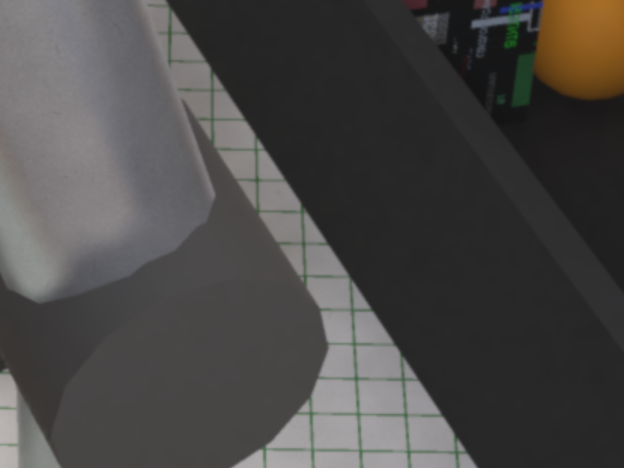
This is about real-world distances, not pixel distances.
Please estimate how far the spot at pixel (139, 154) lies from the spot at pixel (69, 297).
Measured in 3D, the distance from the spot at pixel (139, 154) to the spot at pixel (69, 297) is 0.048 meters.
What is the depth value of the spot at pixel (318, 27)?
The range from the camera to the spot at pixel (318, 27) is 0.969 meters.
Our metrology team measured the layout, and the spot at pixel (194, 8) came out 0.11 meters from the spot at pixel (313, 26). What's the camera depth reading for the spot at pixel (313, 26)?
Relative to the camera, the spot at pixel (313, 26) sits at a depth of 0.94 meters.
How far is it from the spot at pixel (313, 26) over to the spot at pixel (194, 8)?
Between the spot at pixel (313, 26) and the spot at pixel (194, 8), the distance is 0.11 meters.
